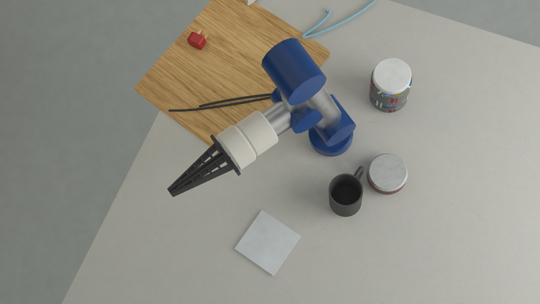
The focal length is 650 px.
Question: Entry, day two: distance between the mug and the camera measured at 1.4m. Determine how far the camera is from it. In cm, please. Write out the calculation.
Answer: Distance = 140.0 cm, as given
No estimate is needed, so the answer is 140.0 cm.
